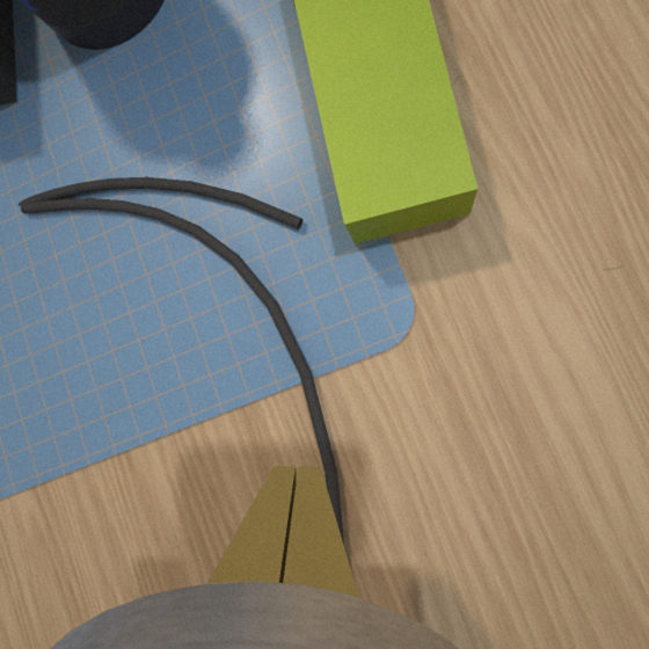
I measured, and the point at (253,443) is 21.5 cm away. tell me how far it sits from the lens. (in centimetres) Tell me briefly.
No need to estimate: it's 21.5 cm.
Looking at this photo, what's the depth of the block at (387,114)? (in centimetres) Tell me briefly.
The camera is 18.4 cm from the block at (387,114).
